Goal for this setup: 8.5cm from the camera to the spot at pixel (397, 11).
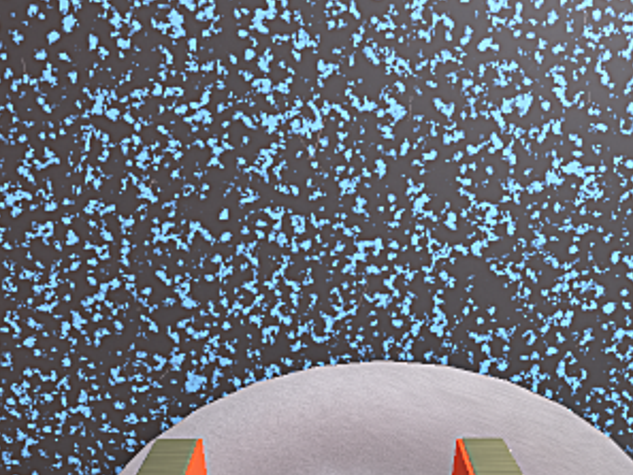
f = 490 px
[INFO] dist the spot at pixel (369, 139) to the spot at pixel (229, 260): 6.7cm
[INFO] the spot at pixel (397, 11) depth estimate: 17.5cm
